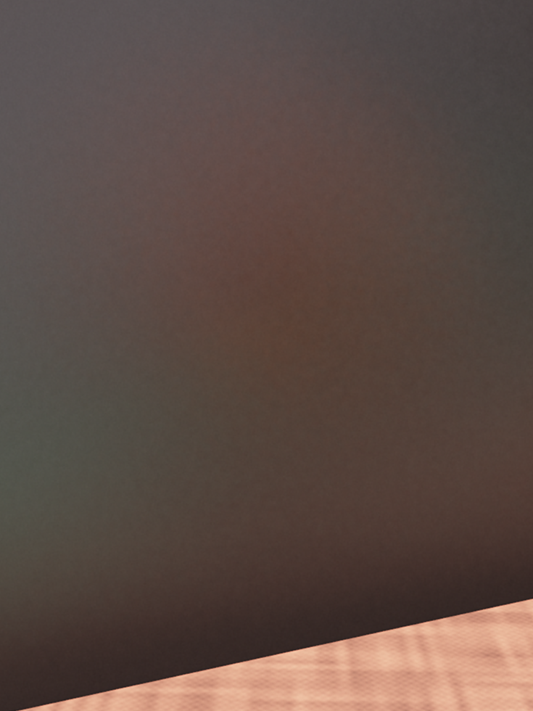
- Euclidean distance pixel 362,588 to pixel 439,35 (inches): 3.2
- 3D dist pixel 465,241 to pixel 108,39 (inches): 2.4
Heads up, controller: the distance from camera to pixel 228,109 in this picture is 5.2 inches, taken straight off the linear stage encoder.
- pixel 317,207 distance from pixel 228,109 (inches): 0.7
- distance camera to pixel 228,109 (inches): 5.2
